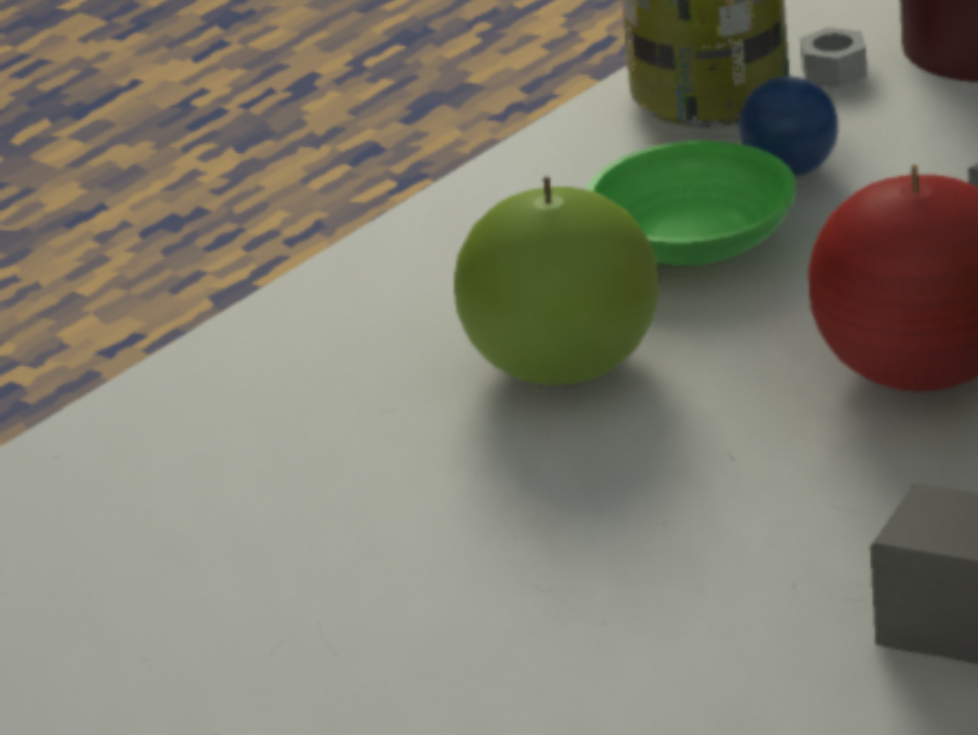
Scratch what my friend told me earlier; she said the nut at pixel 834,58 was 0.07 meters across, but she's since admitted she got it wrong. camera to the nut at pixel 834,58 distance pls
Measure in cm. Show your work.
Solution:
Real span ≈ 2.6 cm
Edges: (801, 57), (865, 57)
Apparent span = 865 - 801 = 64 px
Focal length ≈ 4610 px
Depth = focal length × real span / apparent span = 4610 × 2.6 / 64 = 187.3 cm
